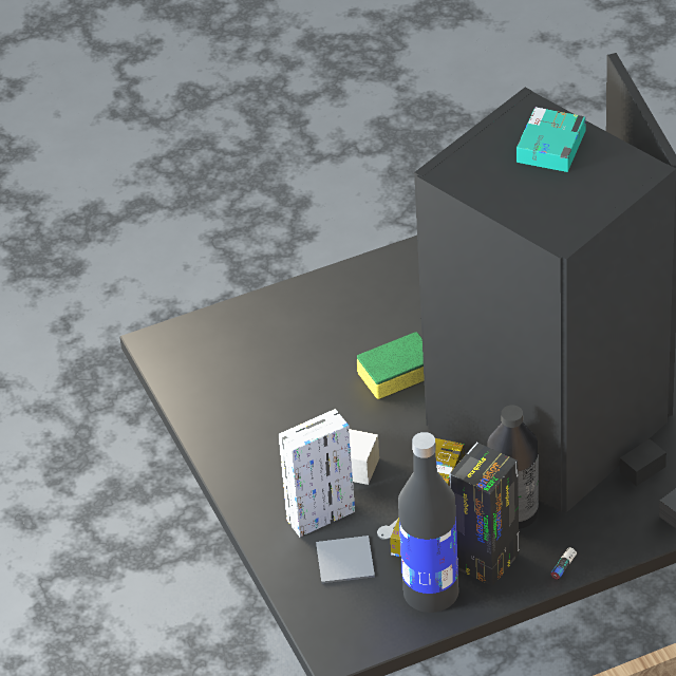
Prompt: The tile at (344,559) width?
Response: The true width of the tile at (344,559) is 0.2 ft.

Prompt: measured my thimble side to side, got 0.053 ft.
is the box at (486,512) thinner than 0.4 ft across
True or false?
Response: True.

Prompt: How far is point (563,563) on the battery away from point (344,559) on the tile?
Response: The direct distance between point (563,563) on the battery and point (344,559) on the tile works out to 1 ft.

